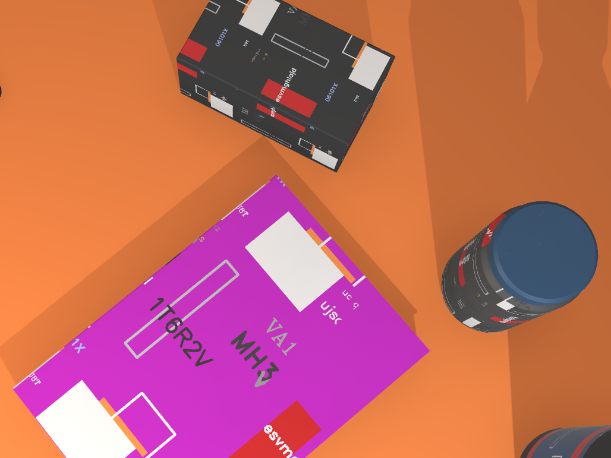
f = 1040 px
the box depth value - 67.2 cm
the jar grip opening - 6.1 cm
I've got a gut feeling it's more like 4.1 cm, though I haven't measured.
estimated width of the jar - 6.1 cm
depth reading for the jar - 57.4 cm
